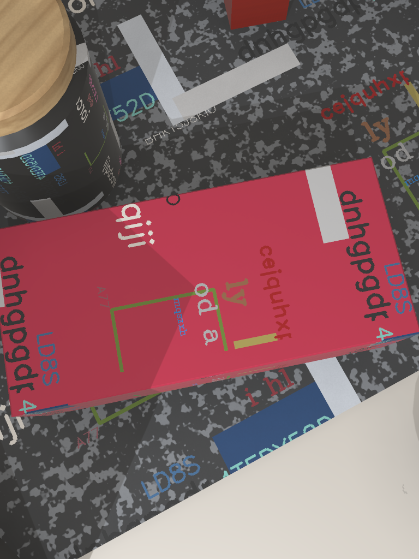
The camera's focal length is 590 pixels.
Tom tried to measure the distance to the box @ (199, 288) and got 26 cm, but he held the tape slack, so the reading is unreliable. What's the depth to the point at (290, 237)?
26.9 cm.
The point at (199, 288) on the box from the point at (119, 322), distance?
3.9 cm.
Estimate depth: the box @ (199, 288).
26.4 cm.
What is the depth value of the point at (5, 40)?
22.7 cm.
